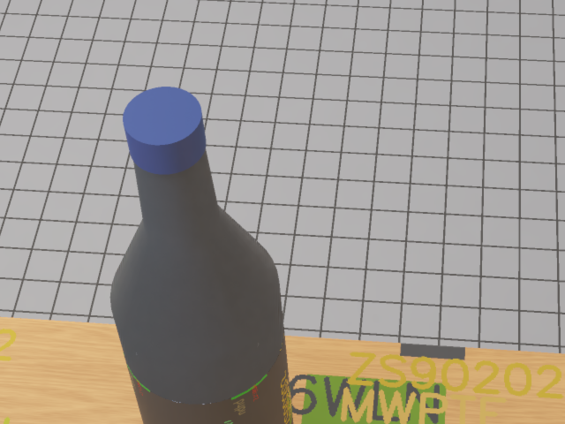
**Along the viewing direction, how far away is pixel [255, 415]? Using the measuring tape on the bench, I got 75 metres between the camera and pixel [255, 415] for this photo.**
That 75 metres doesn't fit this picture. I'd estimate 0.61 metres.

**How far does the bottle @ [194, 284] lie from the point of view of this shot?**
~0.539 metres

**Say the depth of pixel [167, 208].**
~0.511 metres

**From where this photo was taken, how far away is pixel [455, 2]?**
~2.007 metres

